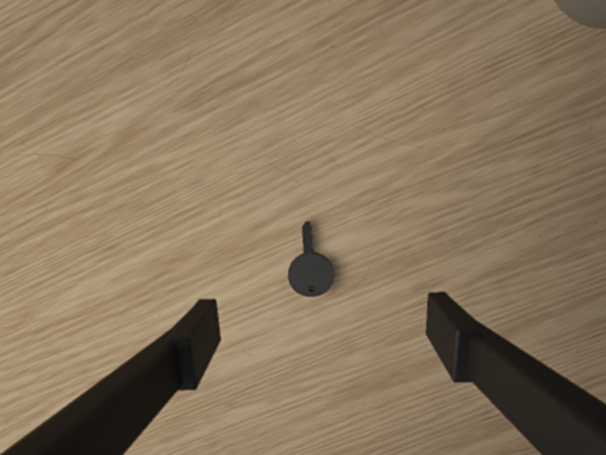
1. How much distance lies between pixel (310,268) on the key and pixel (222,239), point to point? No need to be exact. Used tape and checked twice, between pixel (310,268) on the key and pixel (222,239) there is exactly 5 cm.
5 cm
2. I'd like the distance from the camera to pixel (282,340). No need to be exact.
20 cm
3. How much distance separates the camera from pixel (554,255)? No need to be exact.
18 cm
